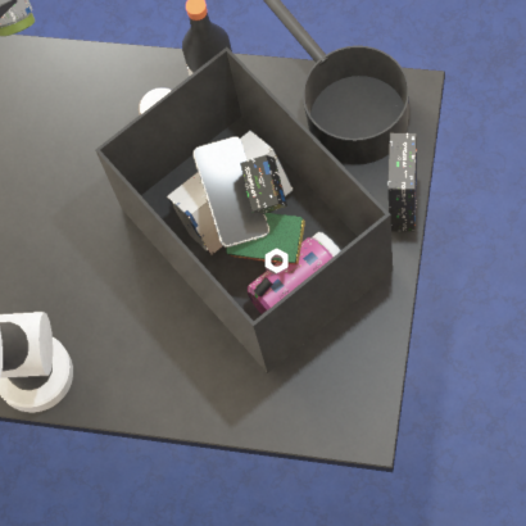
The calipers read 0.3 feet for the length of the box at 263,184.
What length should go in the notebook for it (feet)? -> It's 0.3 feet.
